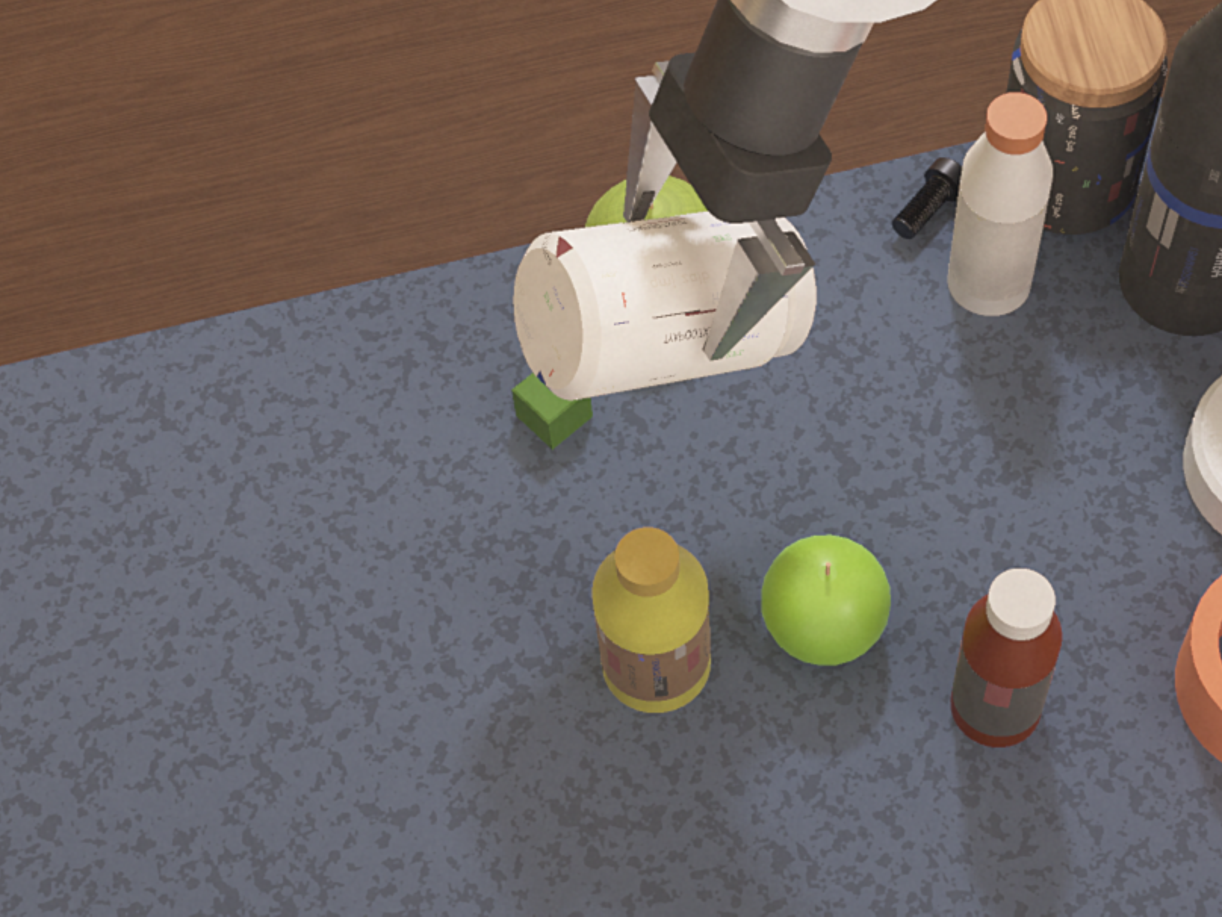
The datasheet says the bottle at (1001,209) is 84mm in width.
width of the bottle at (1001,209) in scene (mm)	84
